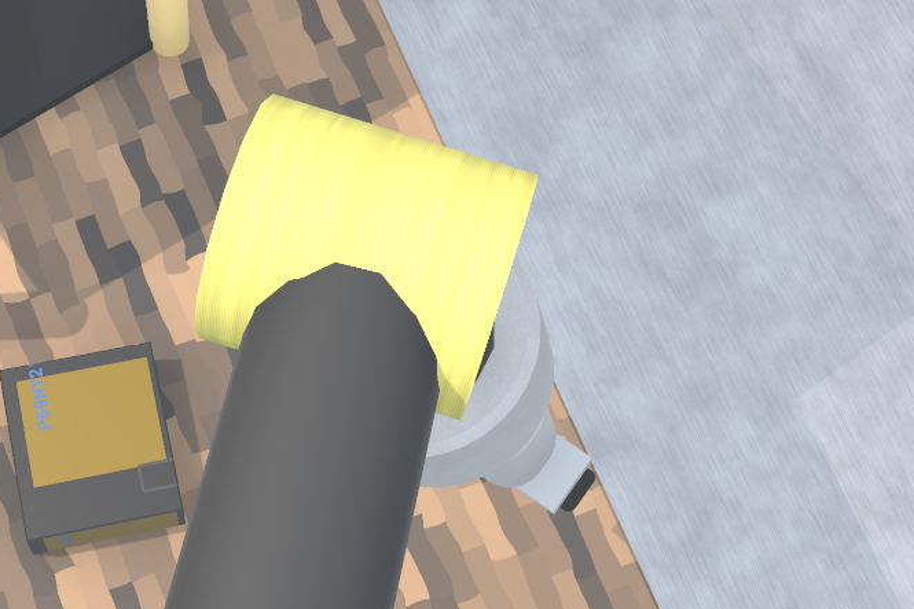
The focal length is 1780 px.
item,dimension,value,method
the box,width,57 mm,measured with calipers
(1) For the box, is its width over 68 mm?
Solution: No
